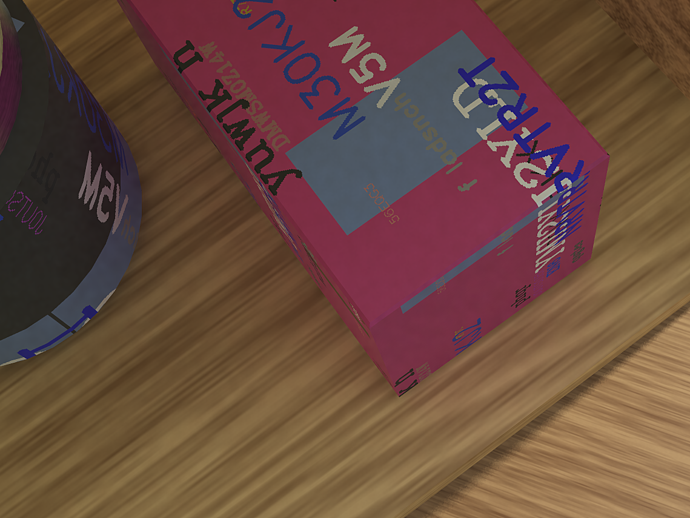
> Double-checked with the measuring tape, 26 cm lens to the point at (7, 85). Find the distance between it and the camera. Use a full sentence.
Along the camera's viewing axis, the point at (7, 85) is 26 cm out.
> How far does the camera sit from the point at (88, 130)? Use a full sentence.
The point at (88, 130) is at a depth of 30 cm.
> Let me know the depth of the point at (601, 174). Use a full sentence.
The distance from the camera to the point at (601, 174) is 26.7 cm.
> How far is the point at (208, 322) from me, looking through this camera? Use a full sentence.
The point at (208, 322) sits 33.5 cm from the camera.
